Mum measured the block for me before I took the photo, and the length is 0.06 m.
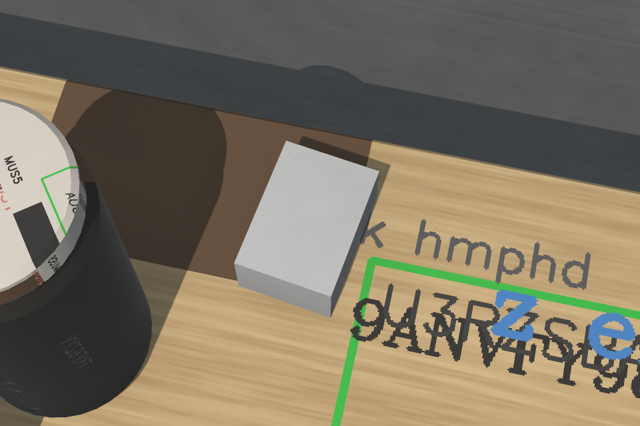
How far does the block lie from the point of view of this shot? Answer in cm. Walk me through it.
Real size = 6.0 cm, as given
Endpoints: (278, 299), (333, 156)
Apparent size = sqrt((333 - 278)**2 + (299 - 156)**2) = 153 px
Focal length ~ 1150 px
Depth = focal length * real size / apparent size = 1150 * 6.0 / 153 = 45.1 cm
